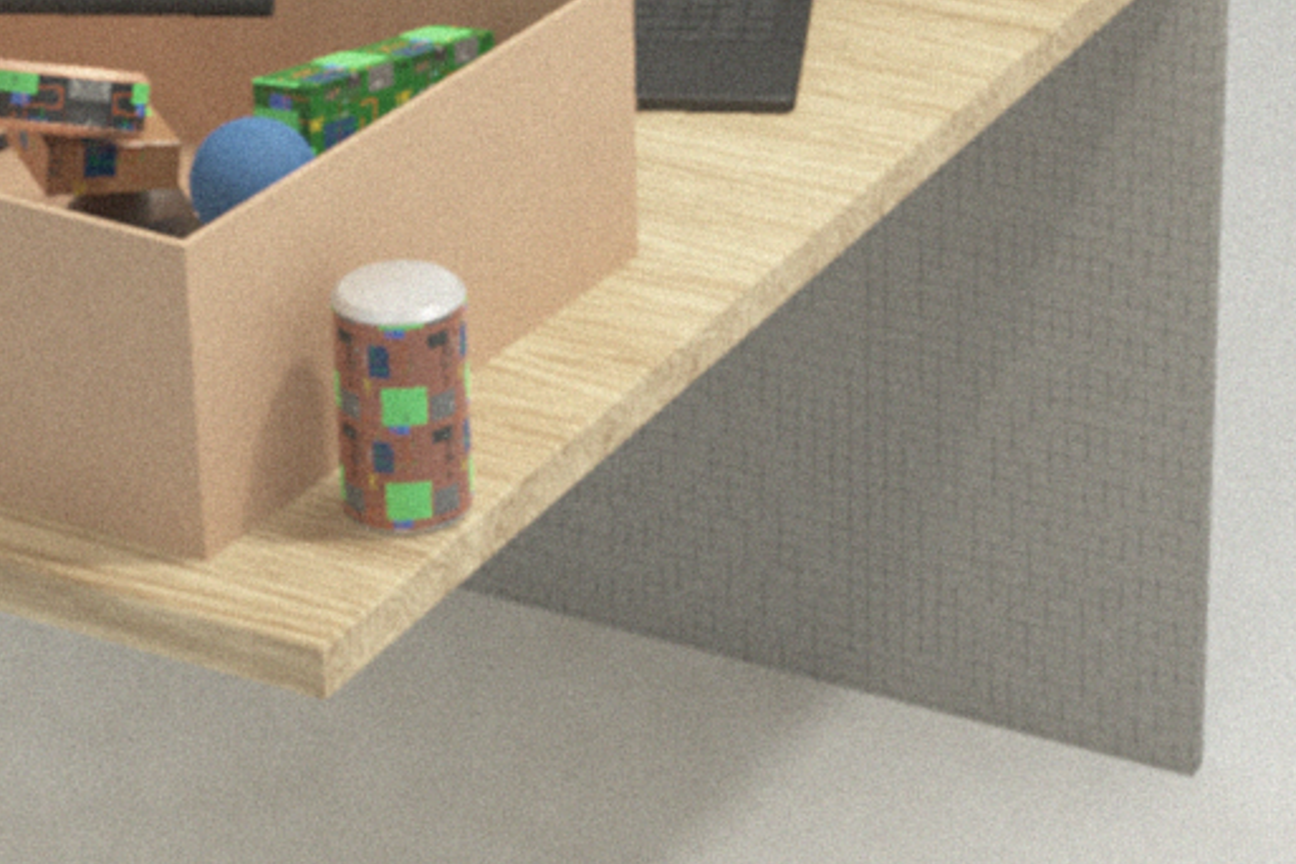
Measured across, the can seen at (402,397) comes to 0.2 feet.
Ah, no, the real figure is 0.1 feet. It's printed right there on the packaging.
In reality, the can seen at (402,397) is 0.1 feet wide.
